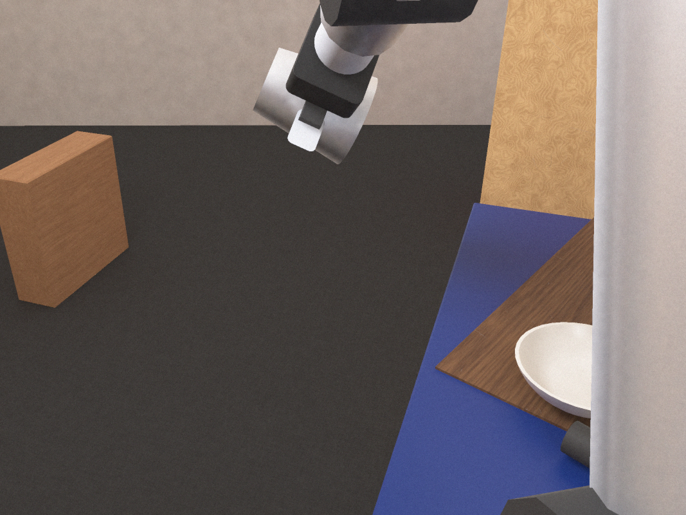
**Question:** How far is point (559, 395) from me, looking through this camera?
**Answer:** 21 inches.

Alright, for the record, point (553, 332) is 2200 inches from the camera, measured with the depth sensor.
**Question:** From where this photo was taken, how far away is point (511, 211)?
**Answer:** 33 inches.

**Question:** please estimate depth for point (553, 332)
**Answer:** About 22.6 inches, going by the photo. Is 2200 inches a typo?

